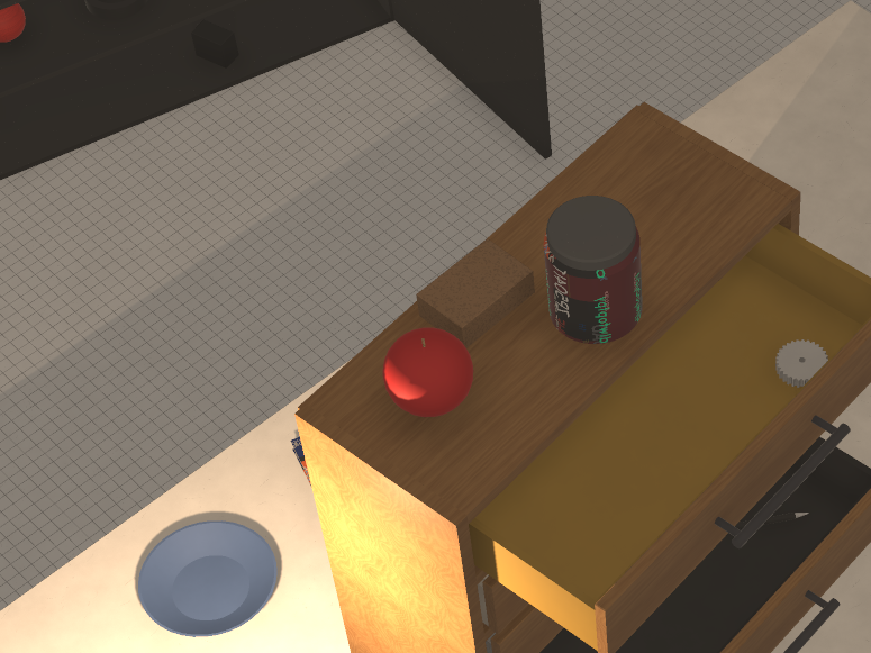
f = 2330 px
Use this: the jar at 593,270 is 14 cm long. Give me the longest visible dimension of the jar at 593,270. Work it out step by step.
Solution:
Actual span ≈ 14.0 cm, as given
There's nothing to calculate: the length is 14.0 cm.
